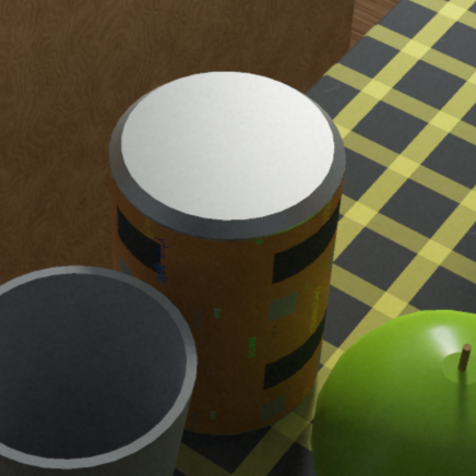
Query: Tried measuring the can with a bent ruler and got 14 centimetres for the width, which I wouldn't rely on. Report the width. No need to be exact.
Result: approx. 7 centimetres
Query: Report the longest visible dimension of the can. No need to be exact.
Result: approx. 13 centimetres
